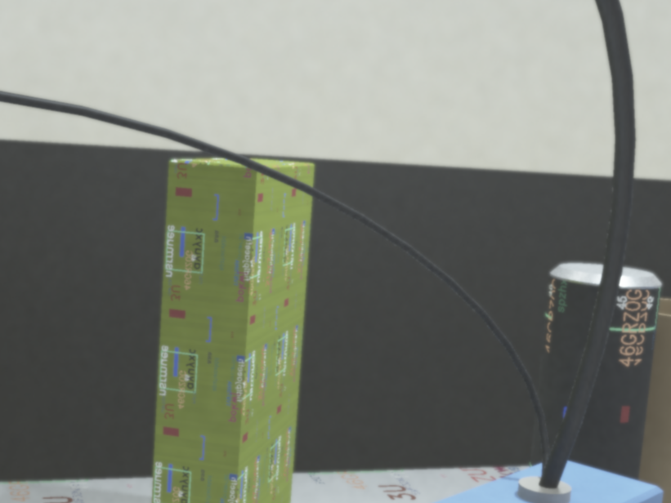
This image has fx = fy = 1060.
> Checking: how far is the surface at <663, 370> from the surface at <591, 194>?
It's about 51 centimetres.
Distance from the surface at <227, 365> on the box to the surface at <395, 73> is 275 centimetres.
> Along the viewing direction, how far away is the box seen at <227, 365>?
42 centimetres from the camera.
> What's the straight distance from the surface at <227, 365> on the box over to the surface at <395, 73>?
It comes to 275 centimetres.
